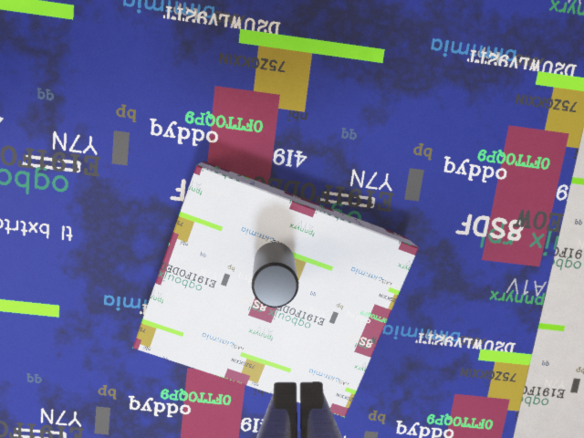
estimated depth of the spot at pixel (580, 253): 1.097 m
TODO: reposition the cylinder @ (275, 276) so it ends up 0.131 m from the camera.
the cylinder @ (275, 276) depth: 0.246 m
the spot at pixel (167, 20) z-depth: 0.295 m
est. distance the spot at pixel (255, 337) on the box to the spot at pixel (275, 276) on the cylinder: 0.07 m
